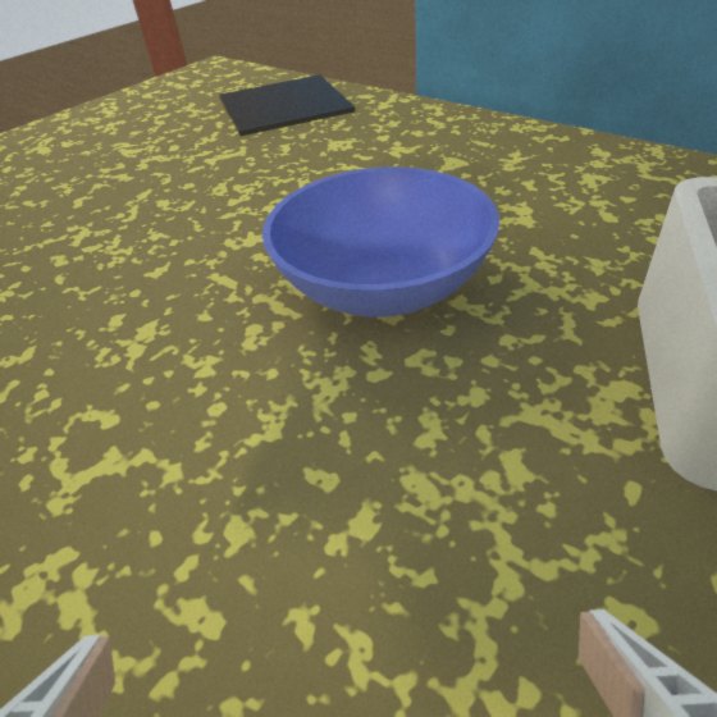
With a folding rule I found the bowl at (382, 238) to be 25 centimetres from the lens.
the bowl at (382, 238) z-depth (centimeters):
25
